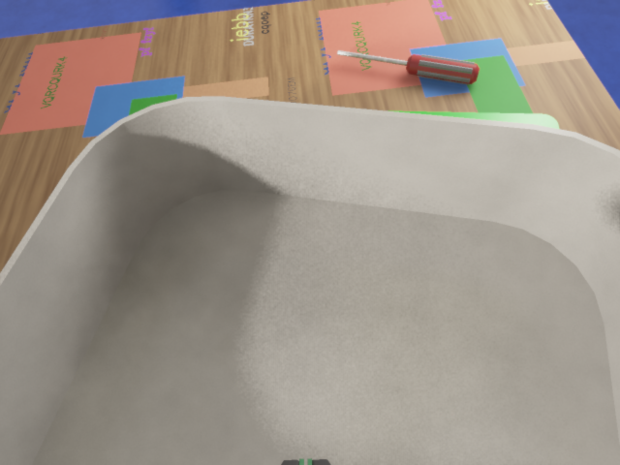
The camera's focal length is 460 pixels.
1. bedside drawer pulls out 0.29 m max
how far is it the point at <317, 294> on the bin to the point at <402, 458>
0.097 m
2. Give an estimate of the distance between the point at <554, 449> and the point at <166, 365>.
0.202 m
